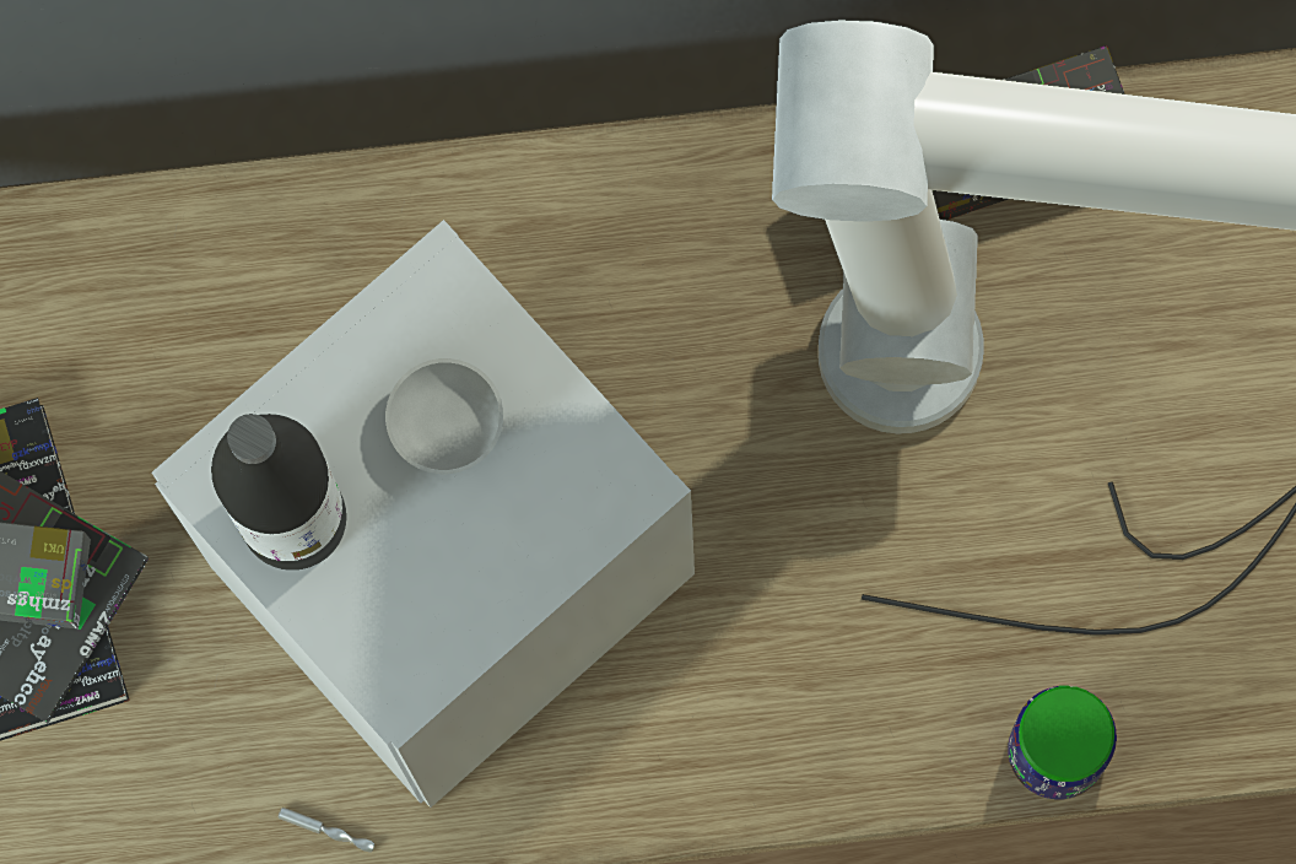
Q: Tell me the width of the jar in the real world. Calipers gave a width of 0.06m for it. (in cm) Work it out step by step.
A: True size = 6.0 cm (as stated)
There's nothing to calculate: the width is 6.0 cm.
